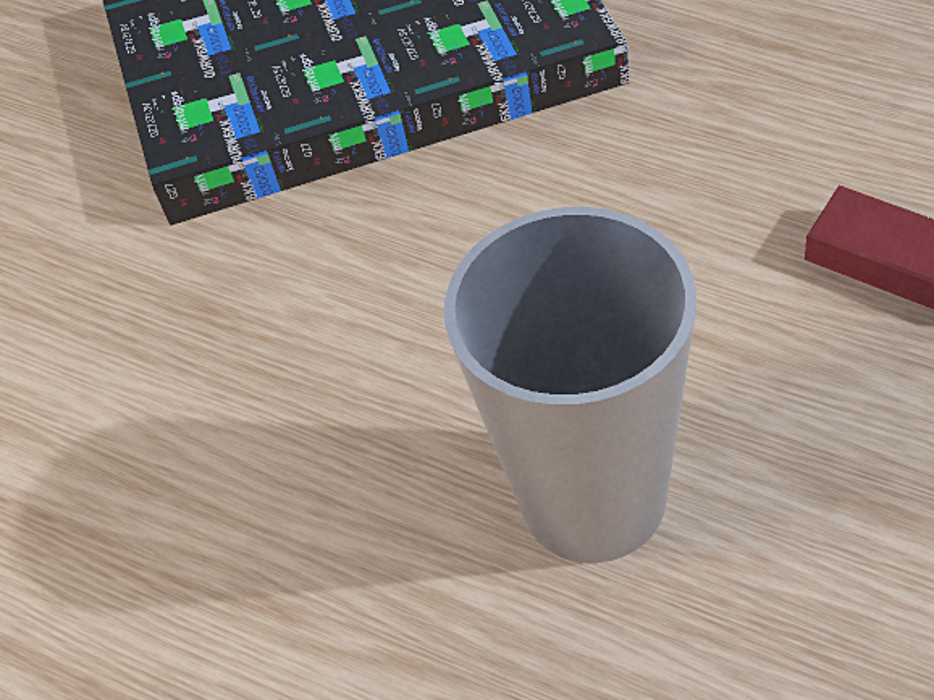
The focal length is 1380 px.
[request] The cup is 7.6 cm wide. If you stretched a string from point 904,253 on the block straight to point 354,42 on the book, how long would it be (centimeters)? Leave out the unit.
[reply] 29.3
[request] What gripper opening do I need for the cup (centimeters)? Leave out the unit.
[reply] 7.6
